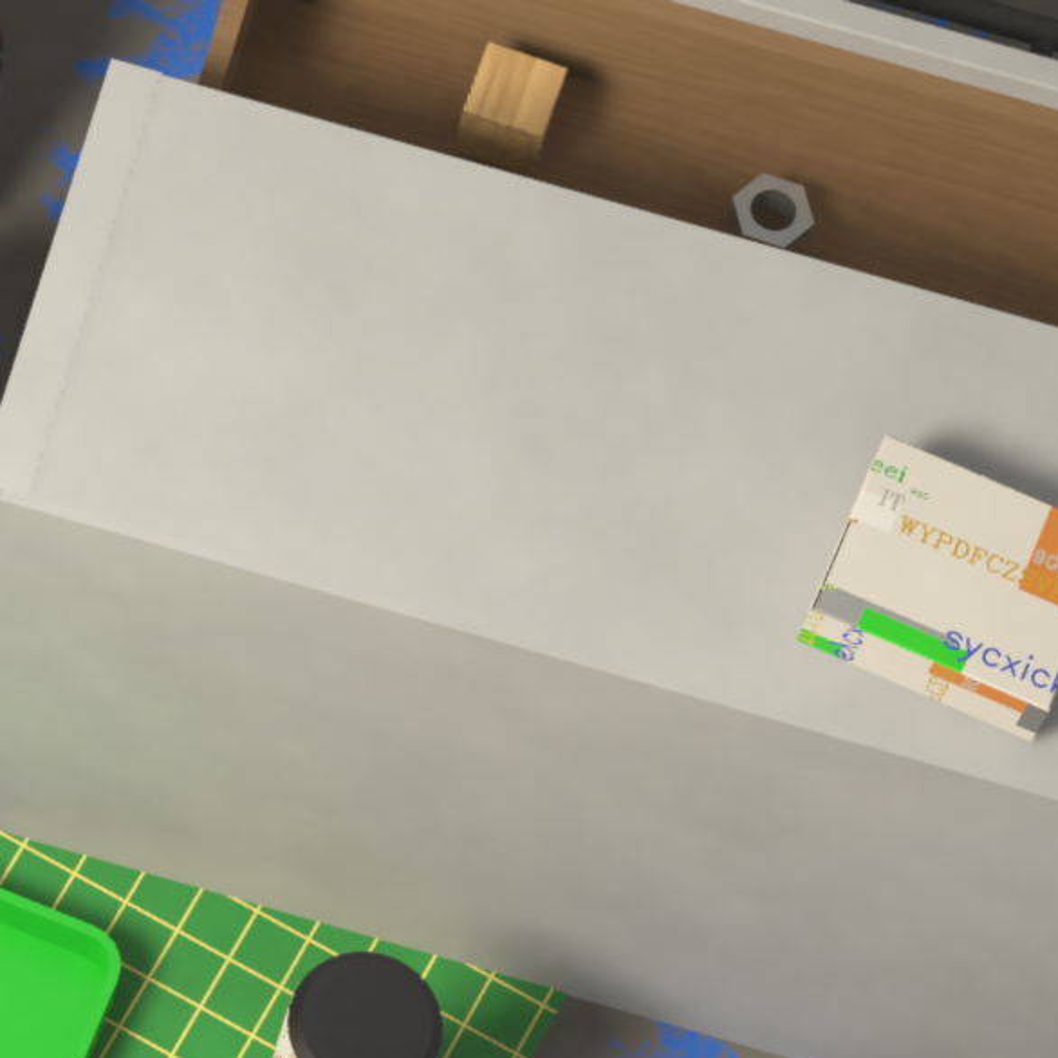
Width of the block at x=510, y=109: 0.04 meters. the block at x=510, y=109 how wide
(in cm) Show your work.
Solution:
True span = 4.0 cm (your figure)
There's nothing to calculate: the width is 4.0 cm.
